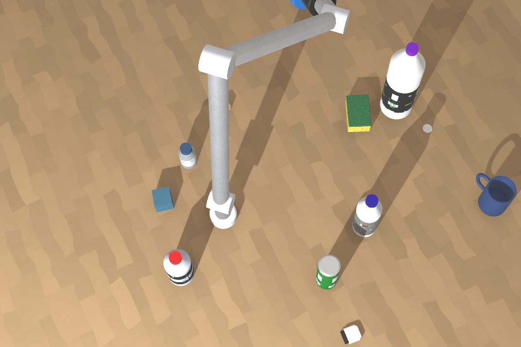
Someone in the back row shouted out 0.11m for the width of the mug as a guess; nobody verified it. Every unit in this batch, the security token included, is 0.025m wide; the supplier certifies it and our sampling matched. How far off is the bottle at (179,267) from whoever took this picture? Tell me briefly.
Somewhere near 1.99m.

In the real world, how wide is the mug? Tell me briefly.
It measures about 0.09m.

